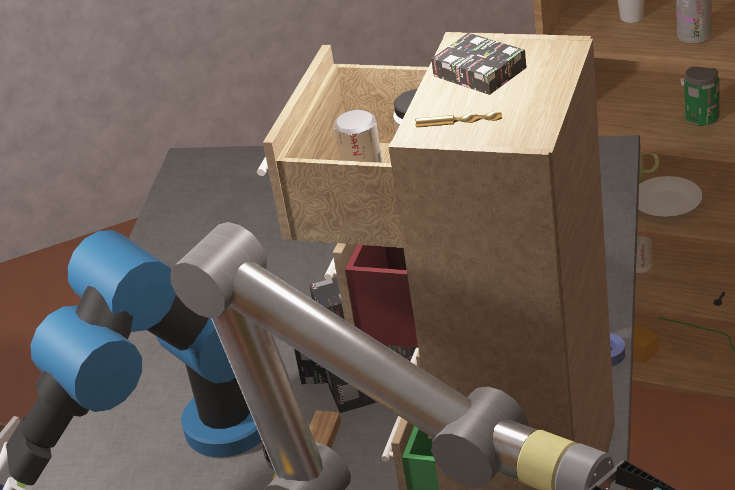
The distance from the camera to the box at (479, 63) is 1.98 m.
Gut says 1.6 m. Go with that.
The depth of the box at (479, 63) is 1.98 m.
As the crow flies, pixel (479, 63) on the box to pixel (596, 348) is 0.48 m.
